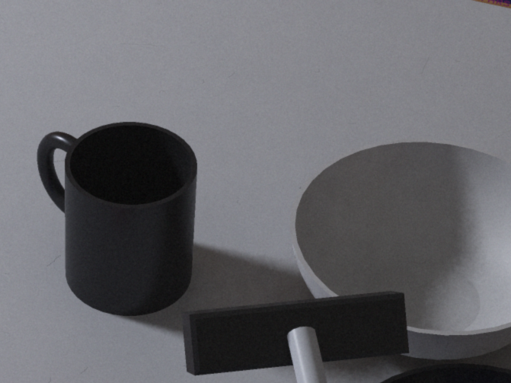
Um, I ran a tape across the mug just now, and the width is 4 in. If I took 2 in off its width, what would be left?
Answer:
That comes to 2 in.
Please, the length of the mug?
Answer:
6 in end to end.
